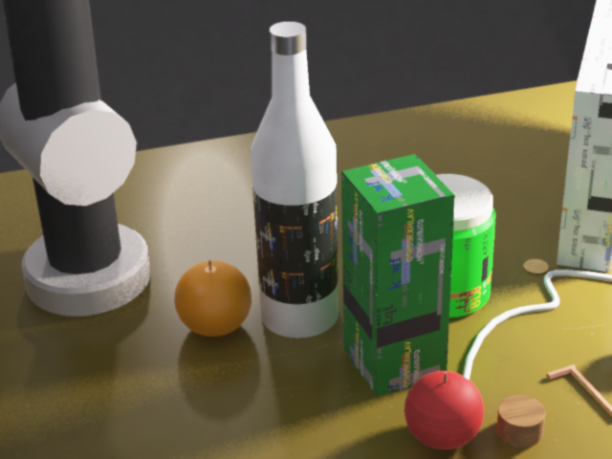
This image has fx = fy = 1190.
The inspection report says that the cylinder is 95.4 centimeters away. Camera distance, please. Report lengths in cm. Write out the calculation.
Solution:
Distance from the camera ≈ 95.4 cm (from the question)
Answer: 95.4 cm
